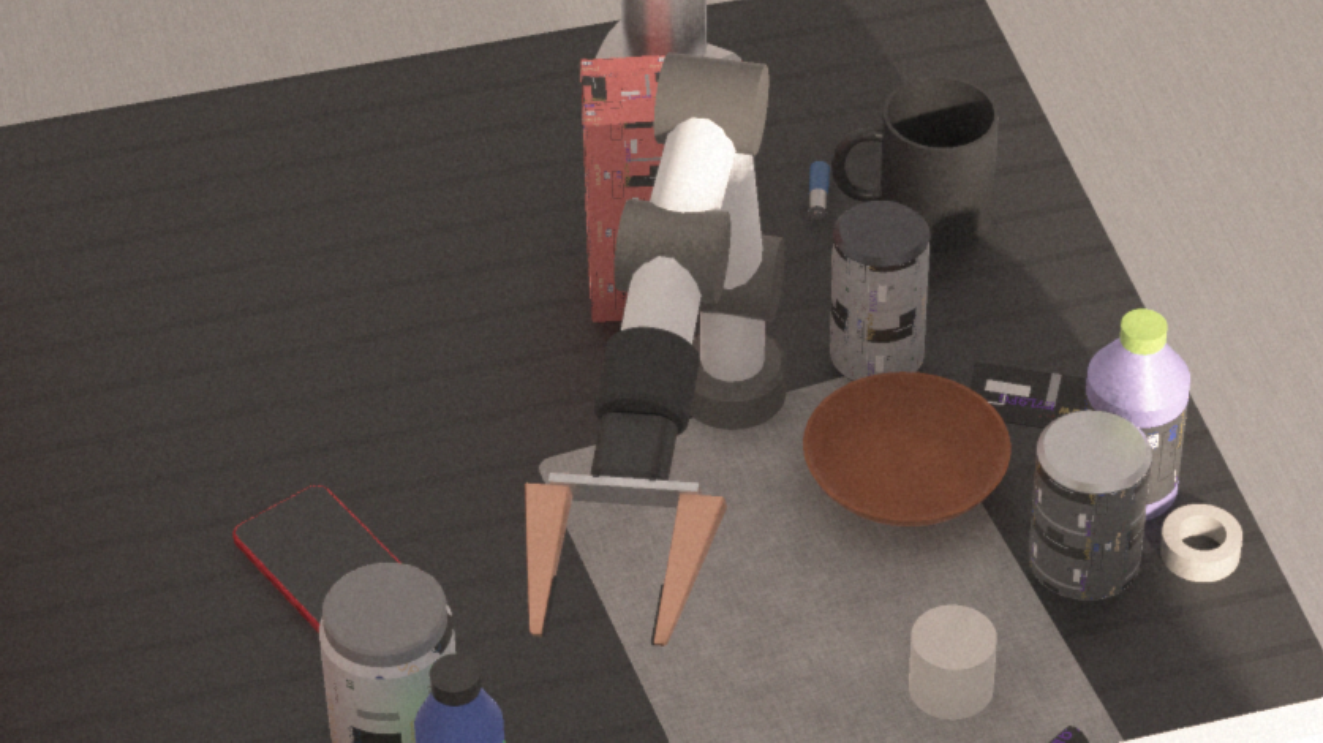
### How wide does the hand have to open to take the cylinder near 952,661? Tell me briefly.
The physical width of the cylinder near 952,661 comes out to 0.05 meters.

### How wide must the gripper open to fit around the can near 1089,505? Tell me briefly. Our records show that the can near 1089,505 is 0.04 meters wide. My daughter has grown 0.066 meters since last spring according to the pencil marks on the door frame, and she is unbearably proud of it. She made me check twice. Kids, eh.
The width of the can near 1089,505 is 0.04 meters.

